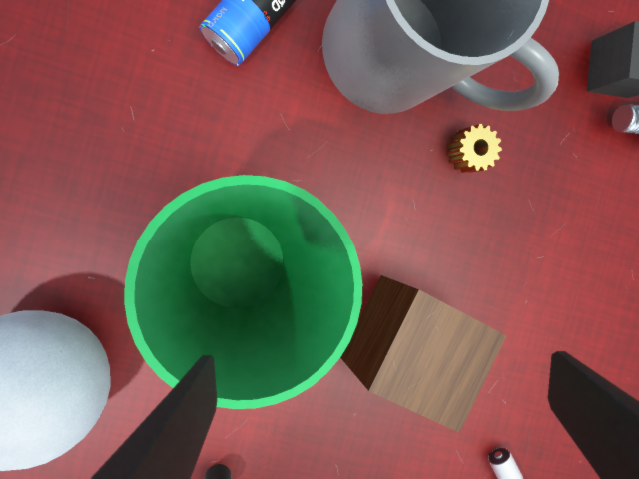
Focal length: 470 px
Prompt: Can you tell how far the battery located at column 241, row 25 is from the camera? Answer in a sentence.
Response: Relative to the camera, the battery located at column 241, row 25 sits at a depth of 22.6 centimetres.

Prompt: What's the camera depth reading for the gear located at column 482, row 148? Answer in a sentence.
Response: Seen from the camera, the gear located at column 482, row 148 lies at a depth of 27.3 centimetres.

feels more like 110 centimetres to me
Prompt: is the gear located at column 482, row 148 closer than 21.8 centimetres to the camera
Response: no

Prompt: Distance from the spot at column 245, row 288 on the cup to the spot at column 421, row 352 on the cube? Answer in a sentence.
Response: The spot at column 421, row 352 on the cube and the spot at column 245, row 288 on the cup are 9.8 centimetres apart.

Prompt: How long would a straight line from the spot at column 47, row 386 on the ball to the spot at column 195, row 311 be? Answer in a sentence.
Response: The Euclidean distance from the spot at column 47, row 386 on the ball to the spot at column 195, row 311 measures 6.4 centimetres.

